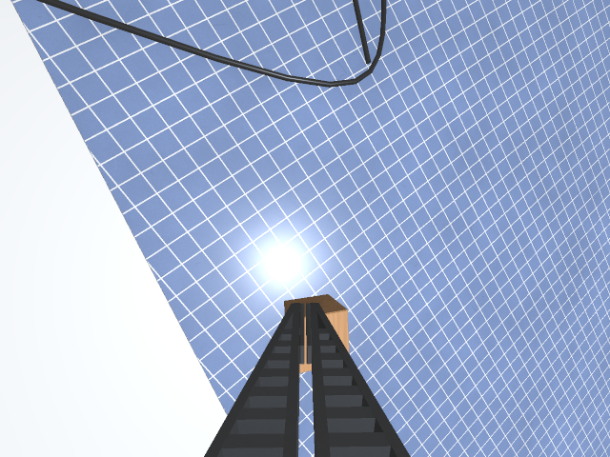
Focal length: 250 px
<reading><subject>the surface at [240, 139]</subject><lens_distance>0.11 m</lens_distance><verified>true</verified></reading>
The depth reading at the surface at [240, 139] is 0.11 m.
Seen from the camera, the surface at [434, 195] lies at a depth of 0.141 m.
